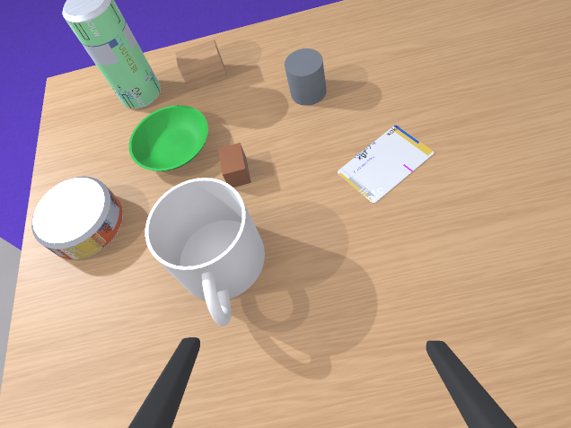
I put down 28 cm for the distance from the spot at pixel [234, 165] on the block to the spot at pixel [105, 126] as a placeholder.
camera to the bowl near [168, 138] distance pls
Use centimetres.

52.8 cm.

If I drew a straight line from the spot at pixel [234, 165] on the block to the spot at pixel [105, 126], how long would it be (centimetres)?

20.4 cm.

